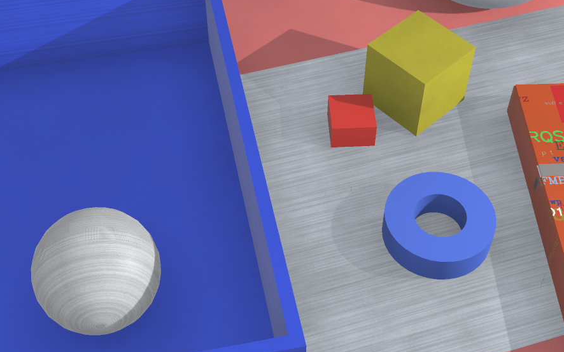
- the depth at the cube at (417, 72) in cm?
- 57.1cm
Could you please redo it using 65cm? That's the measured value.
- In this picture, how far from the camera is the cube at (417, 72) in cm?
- 65cm
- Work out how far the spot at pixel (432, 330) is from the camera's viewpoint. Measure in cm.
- 58.3cm
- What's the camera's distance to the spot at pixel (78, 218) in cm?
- 54.3cm
